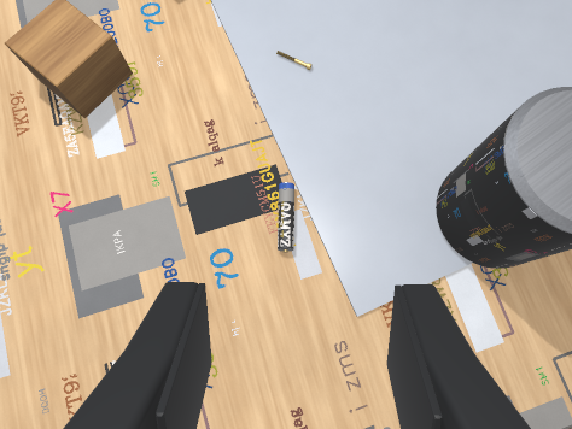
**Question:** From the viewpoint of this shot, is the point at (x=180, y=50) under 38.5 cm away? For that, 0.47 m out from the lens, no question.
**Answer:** No

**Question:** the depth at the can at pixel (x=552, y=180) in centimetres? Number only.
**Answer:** 28.4

